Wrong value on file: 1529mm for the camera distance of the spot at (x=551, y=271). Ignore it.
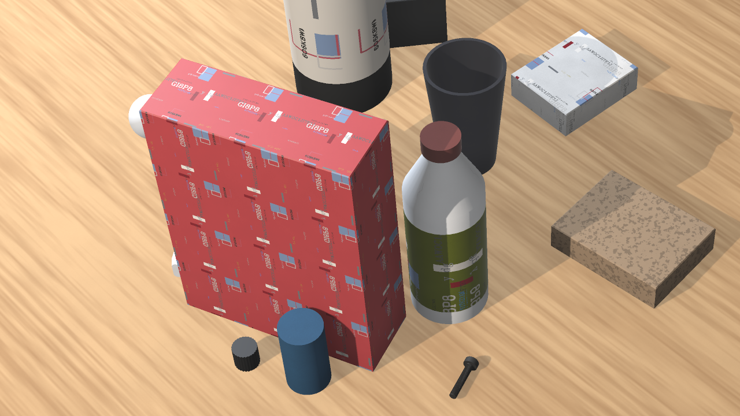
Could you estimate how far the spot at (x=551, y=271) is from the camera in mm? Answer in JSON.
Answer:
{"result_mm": 1316}
